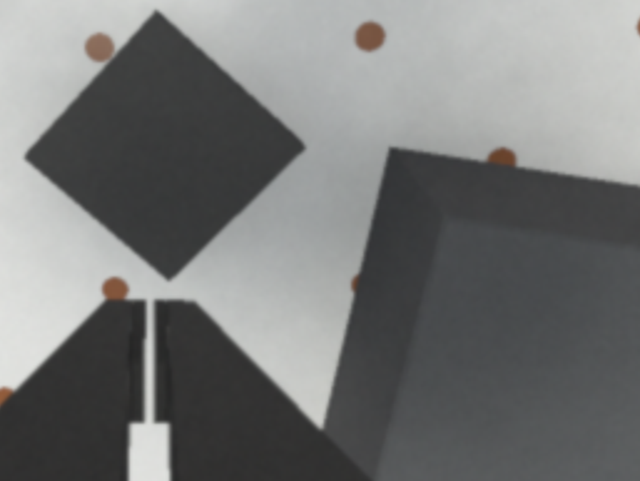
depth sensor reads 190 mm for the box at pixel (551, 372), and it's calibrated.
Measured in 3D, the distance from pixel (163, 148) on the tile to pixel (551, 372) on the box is 98 mm.
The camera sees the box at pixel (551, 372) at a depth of 190 mm.
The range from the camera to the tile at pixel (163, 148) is 199 mm.
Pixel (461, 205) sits 181 mm from the camera.
